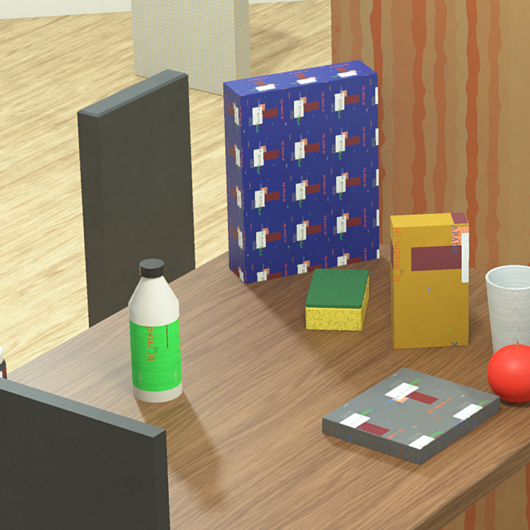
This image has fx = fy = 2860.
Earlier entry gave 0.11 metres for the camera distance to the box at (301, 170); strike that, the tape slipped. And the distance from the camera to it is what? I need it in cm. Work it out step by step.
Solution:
Physical span: about 20.8 cm
Endpoints: (226, 174), (378, 169)
Span in pixels = sqrt((378 - 226)^2 + (174 - 169)^2) = 152 px
Depth = focal length * physical span / span in pixels = 2860 * 20.8 / 152 = 391.4 cm
